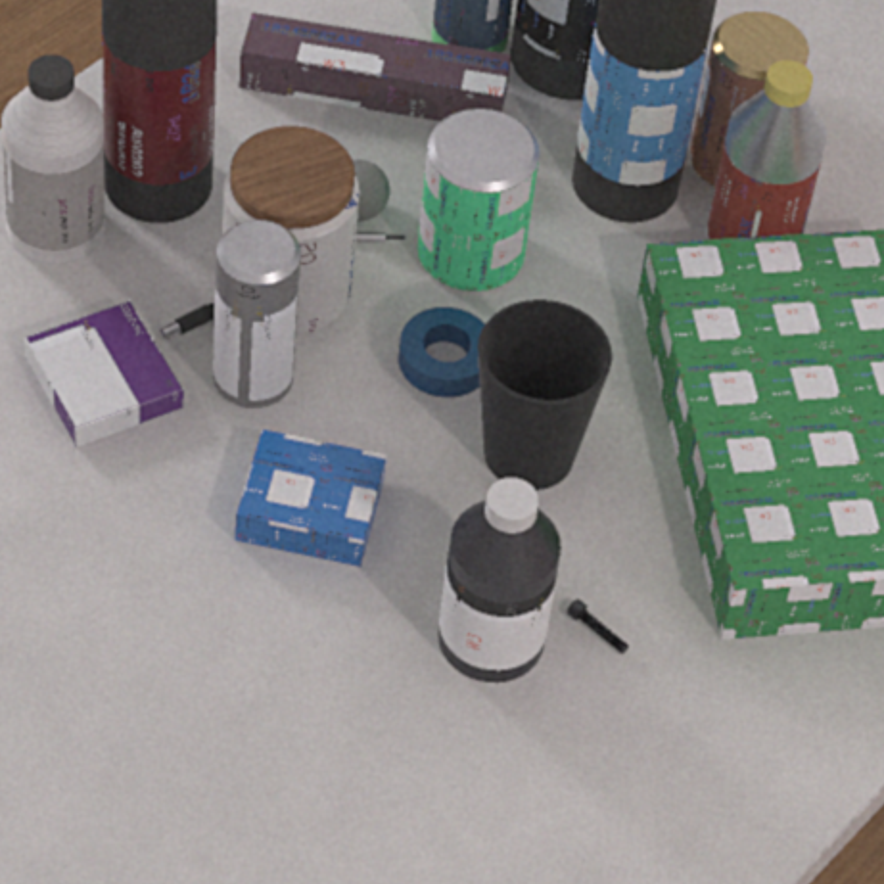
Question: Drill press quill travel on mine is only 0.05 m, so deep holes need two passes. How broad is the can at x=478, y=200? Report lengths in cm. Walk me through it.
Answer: Depth ≈ 201.0 cm
Edges: (422, 194), (531, 206)
Size in pixels = √((531 − 422)² + (206 − 194)²) = 110 px
Focal length ≈ 3040 px
Actual size = depth × size in pixels ÷ focal length = 201.0 × 110 ÷ 3040 = 7.3 cm
